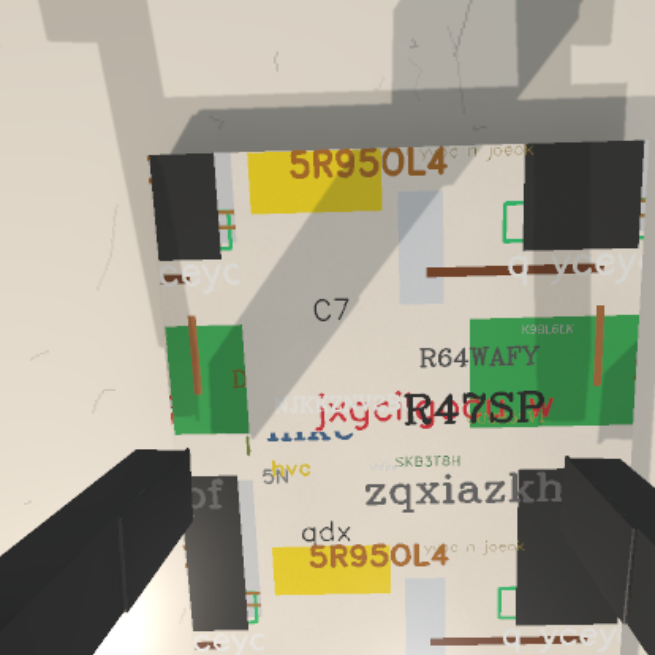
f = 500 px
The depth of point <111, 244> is 13.7 centimetres.
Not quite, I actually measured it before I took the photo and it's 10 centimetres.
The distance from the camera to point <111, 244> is 10 centimetres.
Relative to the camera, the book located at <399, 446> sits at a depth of 9.2 centimetres.
